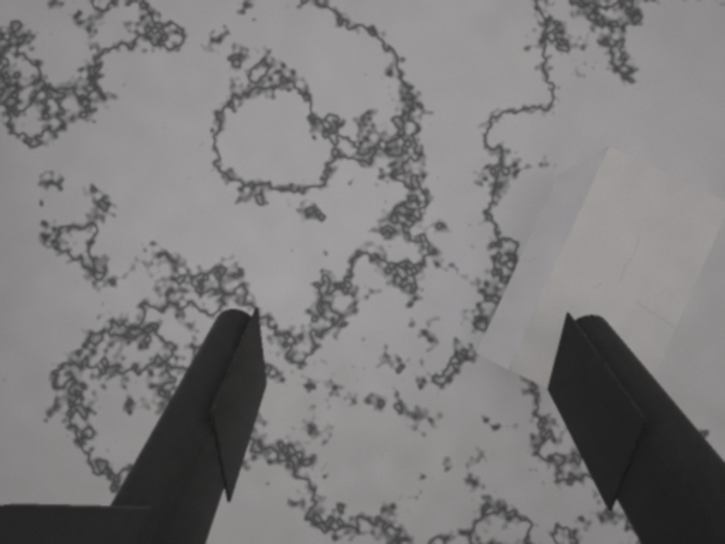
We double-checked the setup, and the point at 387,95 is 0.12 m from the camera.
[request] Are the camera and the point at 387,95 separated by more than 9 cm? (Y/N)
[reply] Y
